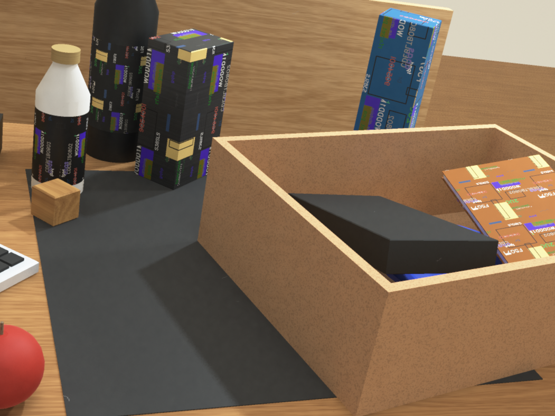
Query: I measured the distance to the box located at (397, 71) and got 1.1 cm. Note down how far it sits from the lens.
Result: It looks closer to 1.118 m, so I'd double-check that 1.1 cm.
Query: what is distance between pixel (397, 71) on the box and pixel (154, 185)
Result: About 0.362 m
